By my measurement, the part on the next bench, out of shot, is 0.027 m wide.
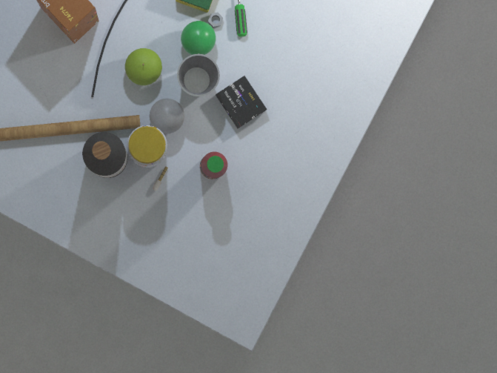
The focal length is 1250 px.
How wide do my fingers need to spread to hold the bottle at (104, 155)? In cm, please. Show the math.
Depth ≈ 217.3 cm
Edge pixels: (88, 138), (121, 171)
Apparent span = √((121 - 88)² + (171 - 138)²) = 47 px
True span = depth · apparent span / focal length = 217.3 · 47 / 1250 = 8.2 cm
